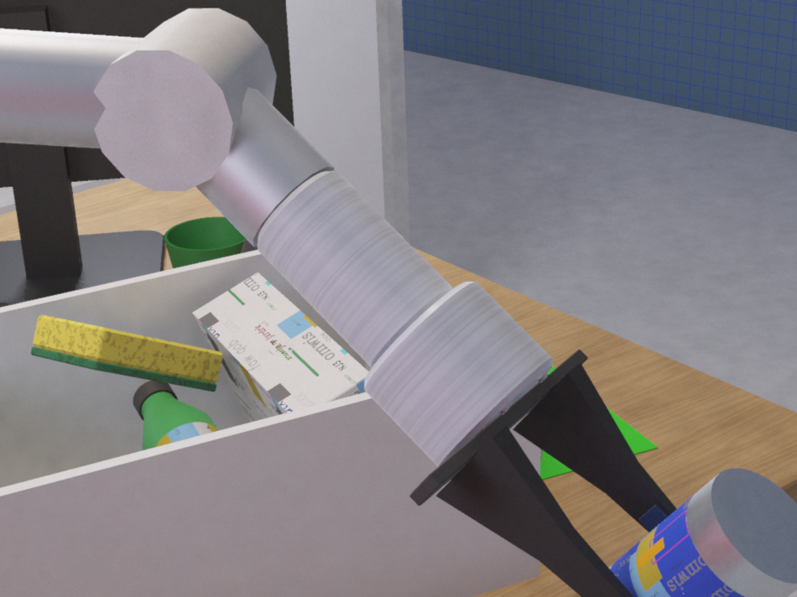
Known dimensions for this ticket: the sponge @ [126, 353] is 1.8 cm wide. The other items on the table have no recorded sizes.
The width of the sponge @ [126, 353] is 1.8 cm.
